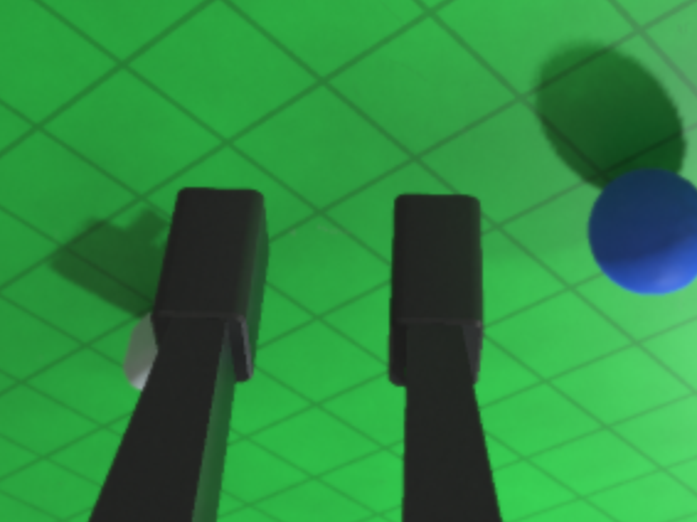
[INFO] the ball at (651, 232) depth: 13.8 inches
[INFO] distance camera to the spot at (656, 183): 14 inches
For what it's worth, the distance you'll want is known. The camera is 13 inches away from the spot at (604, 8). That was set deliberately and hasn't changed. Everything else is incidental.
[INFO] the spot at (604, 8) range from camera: 13 inches
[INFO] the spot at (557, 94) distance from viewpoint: 14.1 inches
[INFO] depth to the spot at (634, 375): 18.6 inches
